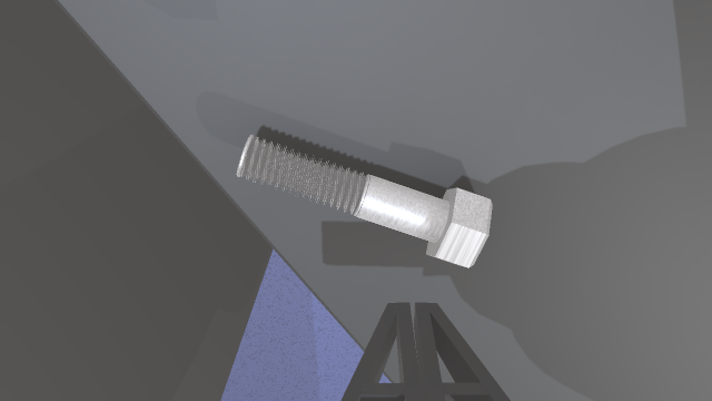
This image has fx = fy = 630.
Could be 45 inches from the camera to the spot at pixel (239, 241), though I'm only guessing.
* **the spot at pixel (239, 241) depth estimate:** 31 inches.
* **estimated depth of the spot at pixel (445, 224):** 6 inches.
